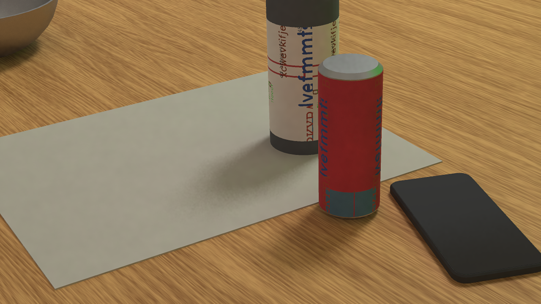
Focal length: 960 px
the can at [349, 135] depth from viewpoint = 30.6 in
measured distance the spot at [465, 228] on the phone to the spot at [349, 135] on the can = 4.8 in
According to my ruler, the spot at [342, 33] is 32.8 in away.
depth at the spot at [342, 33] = 32.8 in
